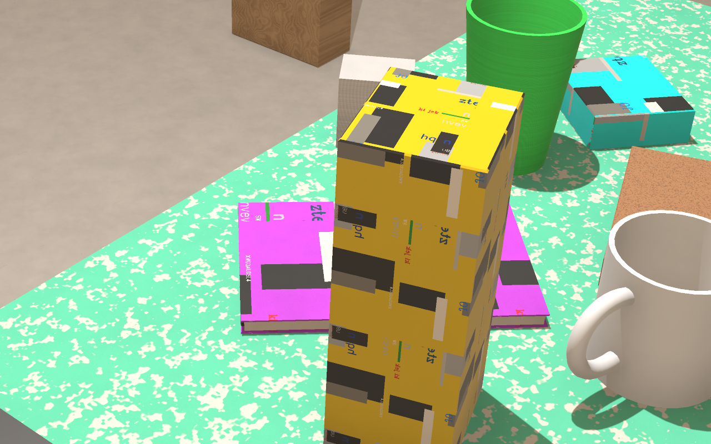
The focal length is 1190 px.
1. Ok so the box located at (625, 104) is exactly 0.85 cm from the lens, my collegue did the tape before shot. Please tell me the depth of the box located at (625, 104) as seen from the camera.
That 0.85 cm doesn't fit this picture. I'd estimate 0.85 metres.
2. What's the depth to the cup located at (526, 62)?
approx. 0.755 metres
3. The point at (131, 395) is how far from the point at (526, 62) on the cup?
approx. 0.327 metres
